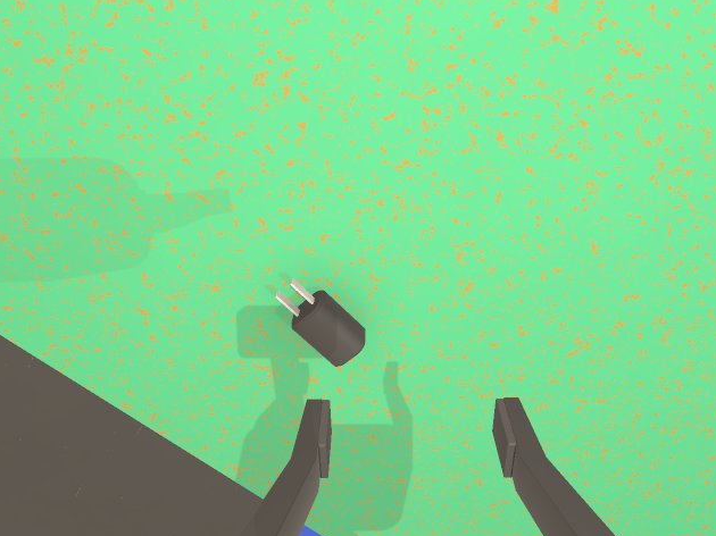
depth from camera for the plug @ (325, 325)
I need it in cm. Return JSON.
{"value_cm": 35.1}
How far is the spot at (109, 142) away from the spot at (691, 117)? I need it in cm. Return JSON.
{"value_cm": 31.6}
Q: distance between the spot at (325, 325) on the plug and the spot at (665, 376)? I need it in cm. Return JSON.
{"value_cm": 23.1}
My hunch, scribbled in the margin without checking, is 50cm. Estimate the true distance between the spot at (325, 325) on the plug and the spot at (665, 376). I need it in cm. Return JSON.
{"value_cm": 23.1}
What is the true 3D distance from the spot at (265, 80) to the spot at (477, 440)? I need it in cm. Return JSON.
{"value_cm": 28.2}
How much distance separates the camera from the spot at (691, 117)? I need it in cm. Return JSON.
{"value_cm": 31.8}
